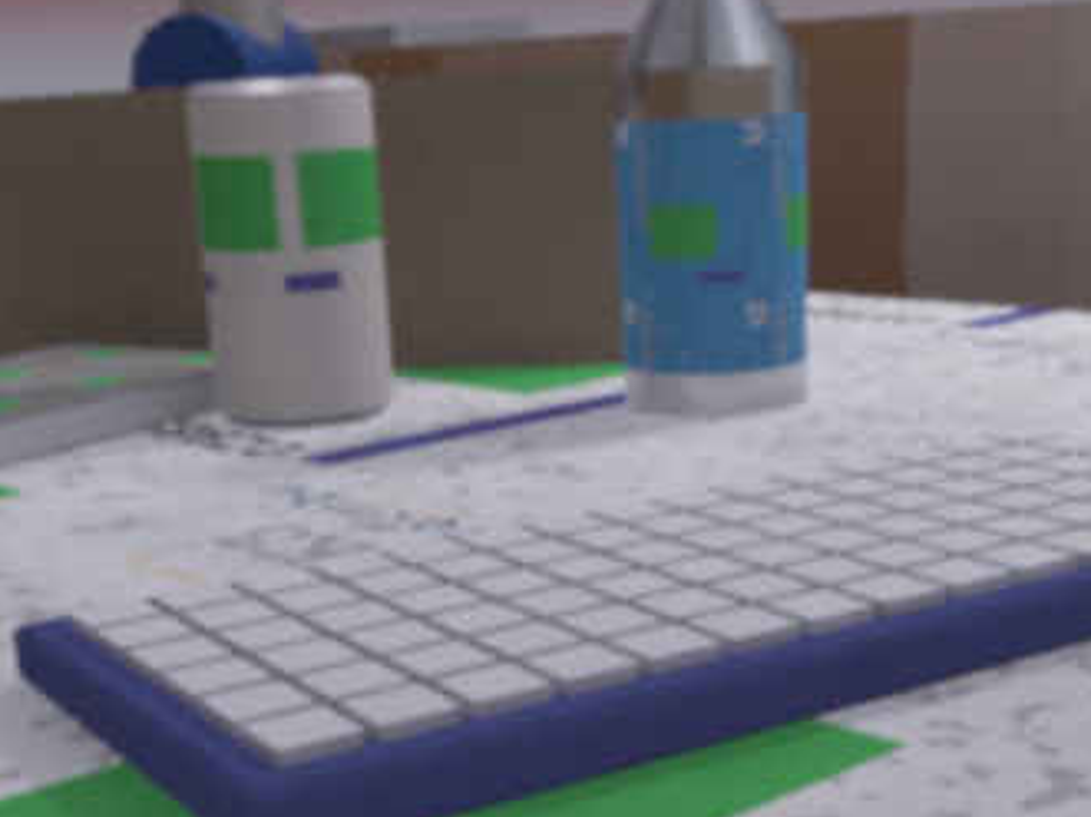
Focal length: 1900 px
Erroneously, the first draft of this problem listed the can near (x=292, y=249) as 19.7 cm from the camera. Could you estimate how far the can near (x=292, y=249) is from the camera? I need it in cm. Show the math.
True span ≈ 12.0 cm
Endpoints: (276, 81), (303, 427)
Apparent span = √((303 - 276)² + (427 - 81)²) = 347 px
Depth = focal length · true span / apparent span = 1900 · 12.0 / 347 = 65.7 cm
